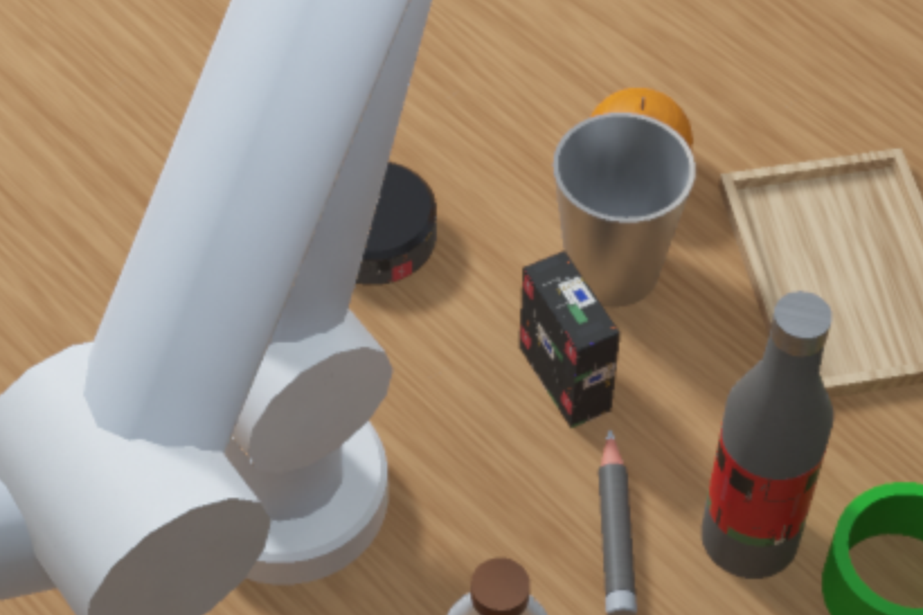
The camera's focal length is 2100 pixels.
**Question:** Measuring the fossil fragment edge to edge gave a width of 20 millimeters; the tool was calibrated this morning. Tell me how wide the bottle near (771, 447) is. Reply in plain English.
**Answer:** For the bottle near (771, 447), the width is 58 millimeters.

